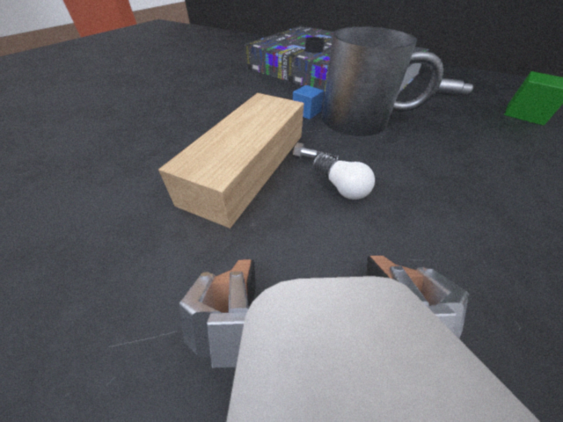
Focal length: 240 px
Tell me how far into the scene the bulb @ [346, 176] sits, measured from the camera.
Approx. 7.1 inches
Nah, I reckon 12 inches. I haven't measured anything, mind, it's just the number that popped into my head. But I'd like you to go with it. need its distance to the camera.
Approx. 7.1 inches
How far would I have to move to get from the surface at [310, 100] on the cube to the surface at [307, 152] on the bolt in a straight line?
Approx. 3.2 inches
